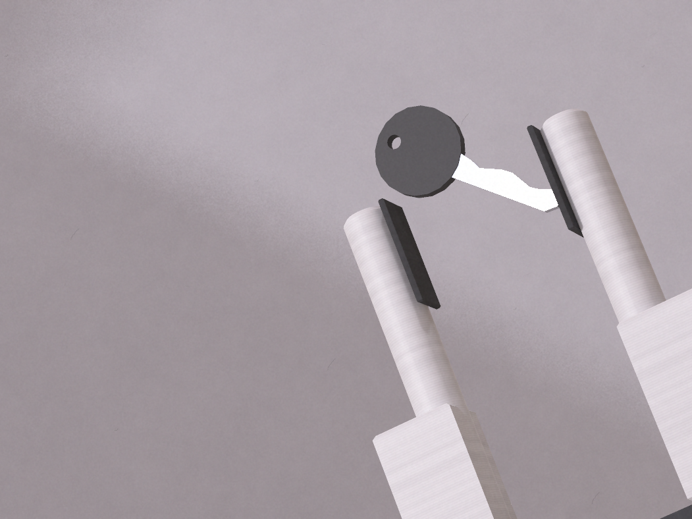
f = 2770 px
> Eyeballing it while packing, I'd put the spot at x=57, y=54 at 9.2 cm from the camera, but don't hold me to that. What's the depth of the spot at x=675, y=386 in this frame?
approx. 70.6 cm
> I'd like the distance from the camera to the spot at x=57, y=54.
approx. 183.4 cm
